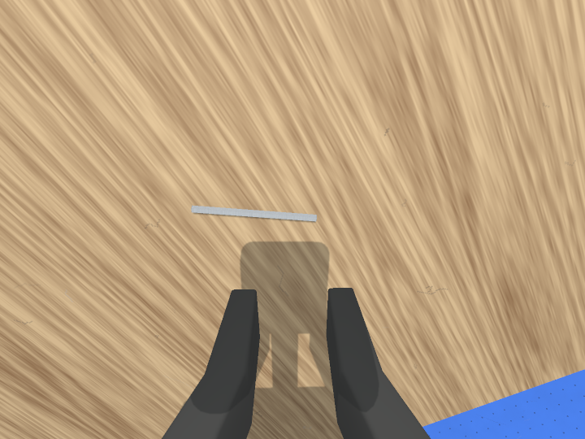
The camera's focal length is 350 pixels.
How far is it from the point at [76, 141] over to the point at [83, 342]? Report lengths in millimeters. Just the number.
117
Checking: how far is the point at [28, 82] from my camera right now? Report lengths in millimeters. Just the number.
134
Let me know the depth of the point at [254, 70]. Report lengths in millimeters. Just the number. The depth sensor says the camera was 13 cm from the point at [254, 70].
130
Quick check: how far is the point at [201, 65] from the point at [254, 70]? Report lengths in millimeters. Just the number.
20
